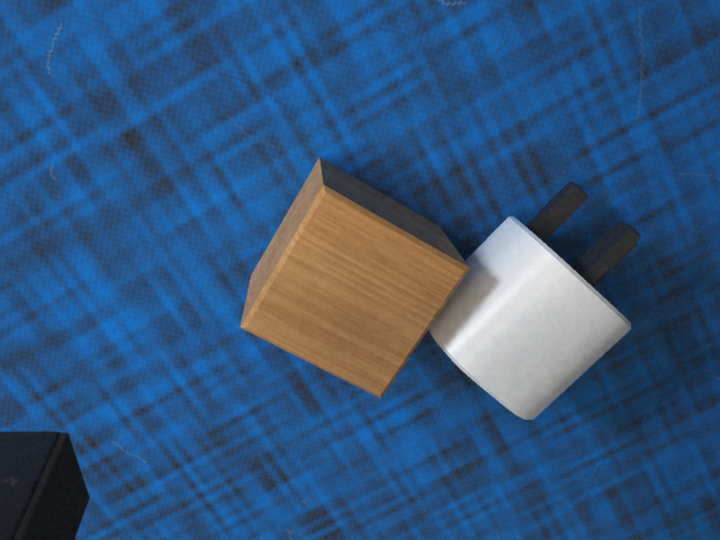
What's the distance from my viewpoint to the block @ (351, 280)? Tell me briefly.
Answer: Close to 6.7 inches.
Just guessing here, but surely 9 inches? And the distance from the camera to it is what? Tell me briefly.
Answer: Maybe 6.7 inches.
